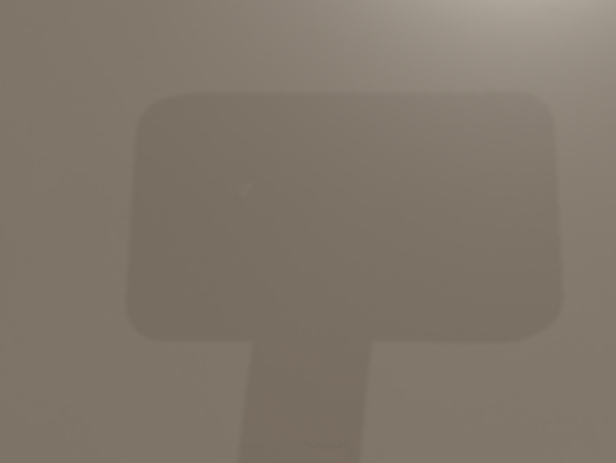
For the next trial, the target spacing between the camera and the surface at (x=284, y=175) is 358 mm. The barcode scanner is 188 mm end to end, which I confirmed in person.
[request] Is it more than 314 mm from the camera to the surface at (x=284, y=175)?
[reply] nope
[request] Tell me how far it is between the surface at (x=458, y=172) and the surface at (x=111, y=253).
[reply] 48 mm
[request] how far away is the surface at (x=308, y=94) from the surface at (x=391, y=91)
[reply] 12 mm
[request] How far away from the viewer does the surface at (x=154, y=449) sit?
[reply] 180 mm
